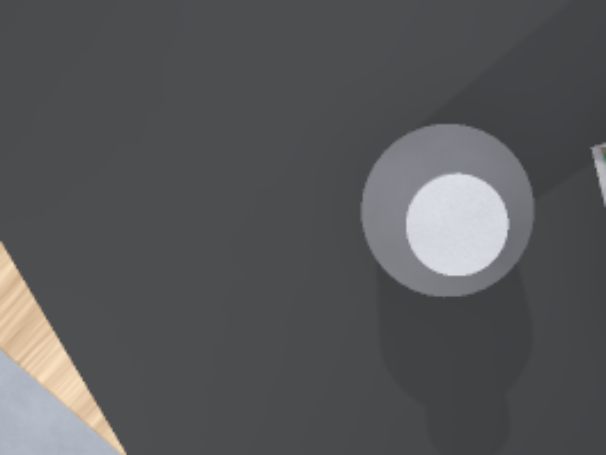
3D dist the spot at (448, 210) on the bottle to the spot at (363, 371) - 206 mm
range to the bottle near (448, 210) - 254 mm
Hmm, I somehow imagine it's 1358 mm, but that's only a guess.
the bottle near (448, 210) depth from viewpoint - 254 mm
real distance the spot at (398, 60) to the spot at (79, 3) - 152 mm
